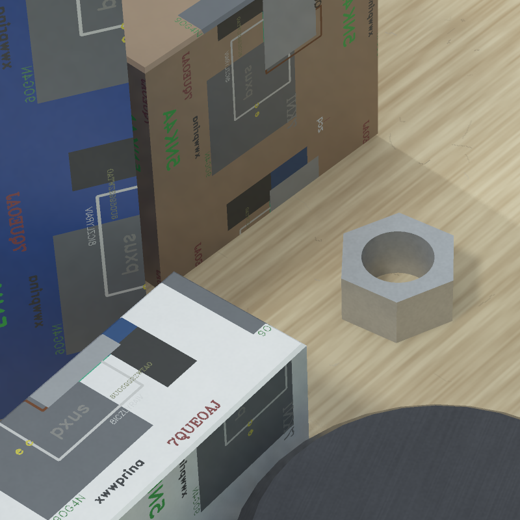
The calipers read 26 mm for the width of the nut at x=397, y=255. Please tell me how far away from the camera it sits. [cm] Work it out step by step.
True size = 2.6 cm (from the question)
Edge pixels: (341, 277), (453, 277)
Size in pixels = 453 - 341 = 112 px
Focal length: about 2730 px
Depth = focal length * true size / size in pixels = 2730 * 2.6 / 112 = 63.4 cm
